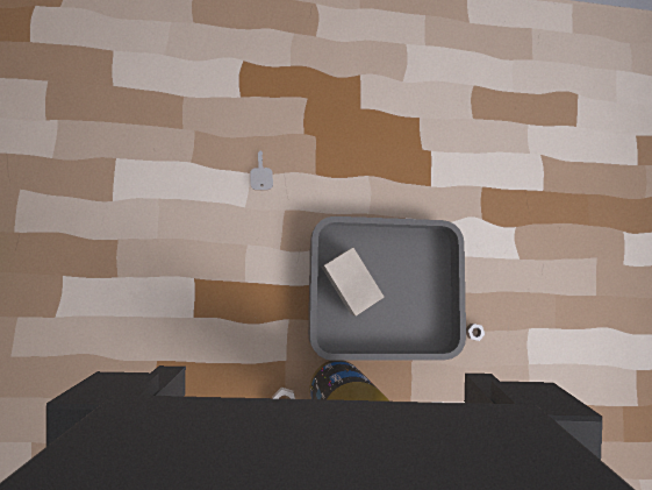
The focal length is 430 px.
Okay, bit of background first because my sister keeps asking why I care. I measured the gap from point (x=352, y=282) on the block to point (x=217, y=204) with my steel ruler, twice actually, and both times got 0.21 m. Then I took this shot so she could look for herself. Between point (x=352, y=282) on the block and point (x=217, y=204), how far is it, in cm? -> 21 centimetres.
